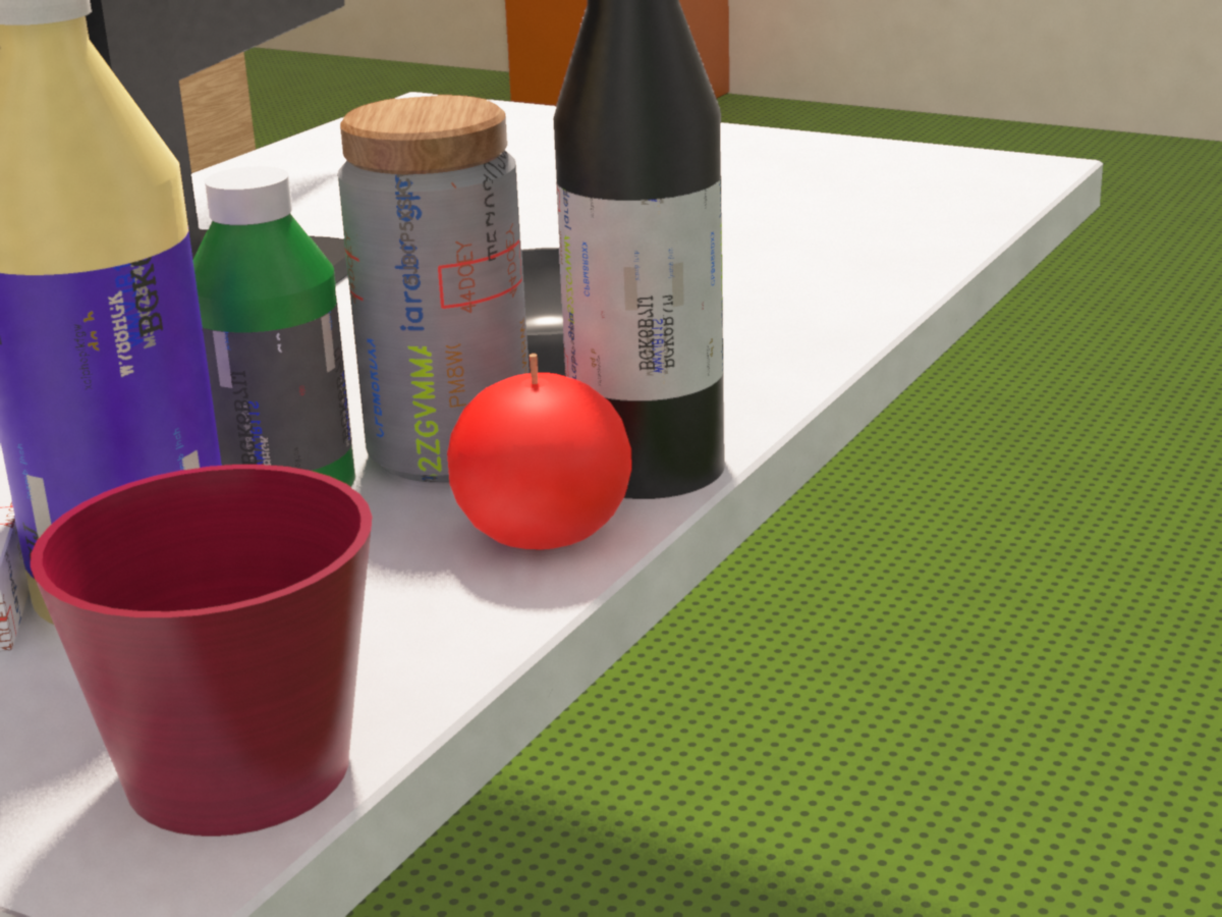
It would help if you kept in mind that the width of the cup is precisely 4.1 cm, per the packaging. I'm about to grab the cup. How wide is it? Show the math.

Physical size = 4.1 cm (given)
Answer: 4.1 cm
